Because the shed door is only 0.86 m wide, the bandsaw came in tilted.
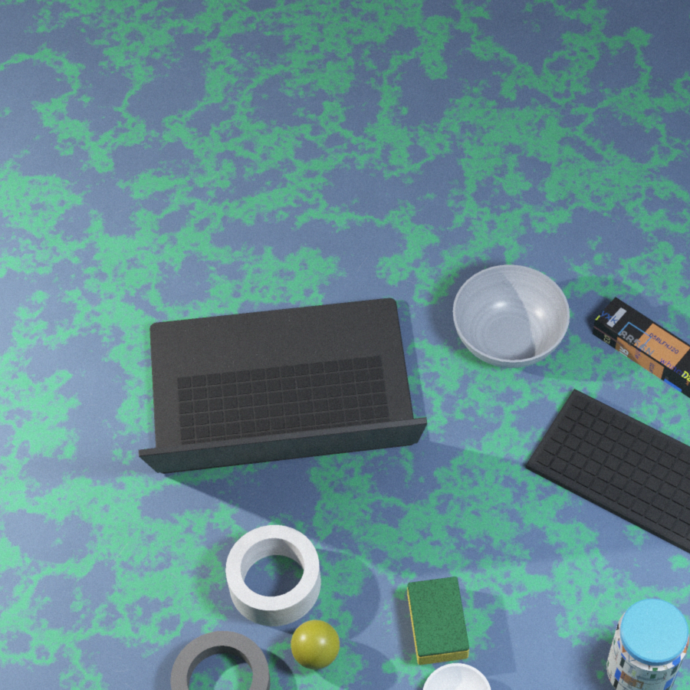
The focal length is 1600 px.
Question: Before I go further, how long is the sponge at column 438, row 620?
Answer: That's around 0.1 m.

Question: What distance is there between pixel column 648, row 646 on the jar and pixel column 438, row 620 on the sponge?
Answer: Around 0.26 m, point to point.

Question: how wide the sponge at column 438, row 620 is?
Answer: Around 0.06 m, I'd say.

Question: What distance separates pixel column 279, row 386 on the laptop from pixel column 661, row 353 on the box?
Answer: roughly 0.5 m

